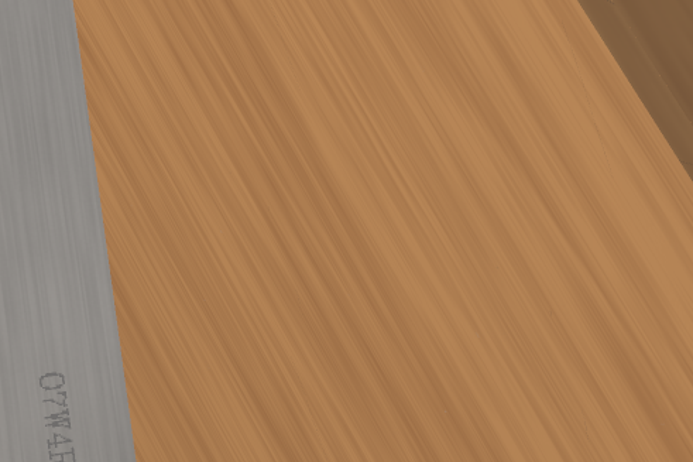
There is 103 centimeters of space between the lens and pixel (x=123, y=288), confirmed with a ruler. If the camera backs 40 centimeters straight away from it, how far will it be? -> 143 centimeters.
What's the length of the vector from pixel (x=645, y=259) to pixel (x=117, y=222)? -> About 35.6 centimeters.
